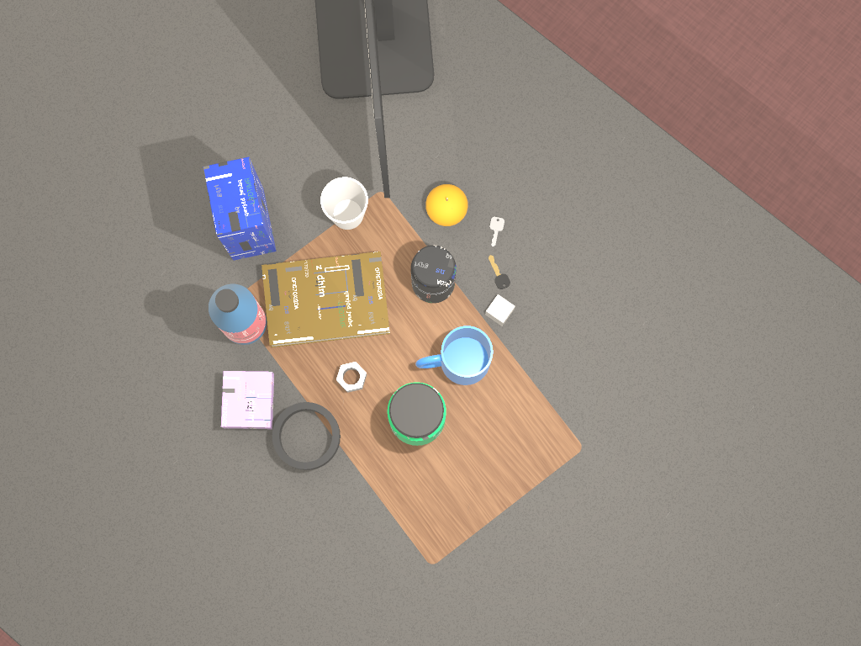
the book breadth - 0.4 feet
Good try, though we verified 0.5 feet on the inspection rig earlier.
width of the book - 0.5 feet
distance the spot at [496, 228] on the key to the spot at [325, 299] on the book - 1.1 feet
